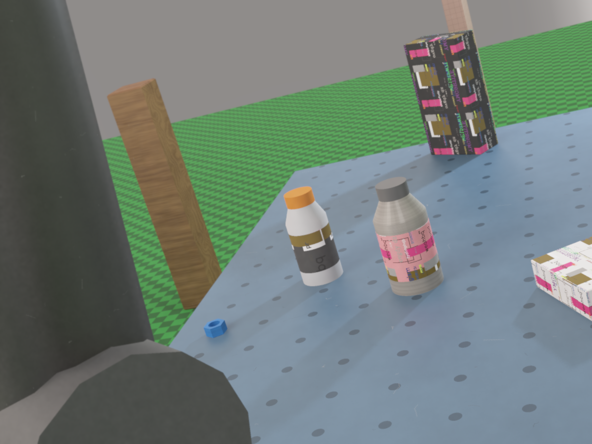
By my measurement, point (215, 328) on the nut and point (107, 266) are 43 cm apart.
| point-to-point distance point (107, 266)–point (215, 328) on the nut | 43 cm. |
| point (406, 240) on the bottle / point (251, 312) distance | 15.6 cm. |
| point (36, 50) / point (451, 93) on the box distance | 74.5 cm. |
